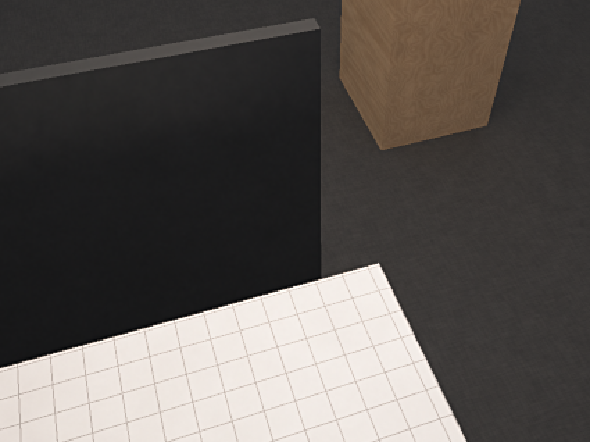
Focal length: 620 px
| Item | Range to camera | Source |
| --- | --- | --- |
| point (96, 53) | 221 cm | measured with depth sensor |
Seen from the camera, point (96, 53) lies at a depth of 221 cm.
